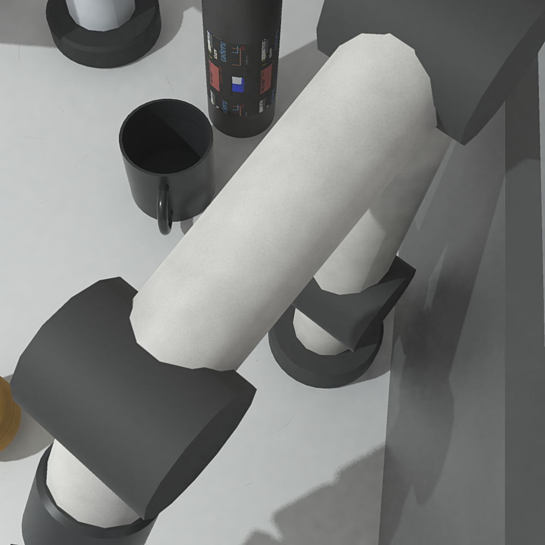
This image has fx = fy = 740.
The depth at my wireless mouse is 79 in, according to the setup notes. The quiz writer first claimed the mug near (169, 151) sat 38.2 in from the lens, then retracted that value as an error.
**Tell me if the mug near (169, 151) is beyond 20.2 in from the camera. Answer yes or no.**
Yes.

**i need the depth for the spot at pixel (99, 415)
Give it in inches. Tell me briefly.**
13.3 in, roughly.

